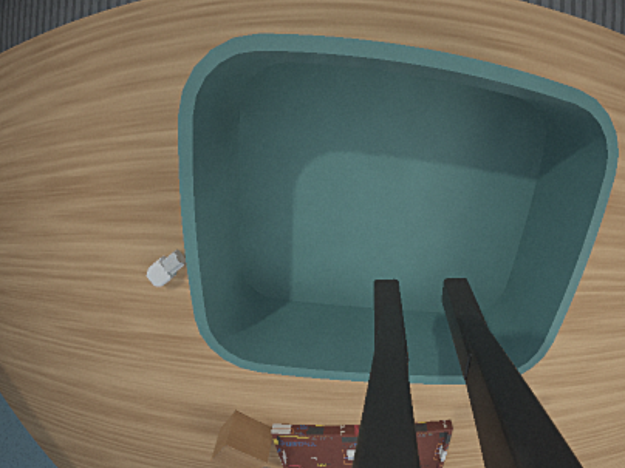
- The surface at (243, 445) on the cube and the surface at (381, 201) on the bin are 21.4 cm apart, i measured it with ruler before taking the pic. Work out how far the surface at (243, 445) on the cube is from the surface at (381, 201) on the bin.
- Based on your figure, 21.4 cm.
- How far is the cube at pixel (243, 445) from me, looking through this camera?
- That's 24.7 cm.
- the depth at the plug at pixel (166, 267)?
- 21.2 cm.
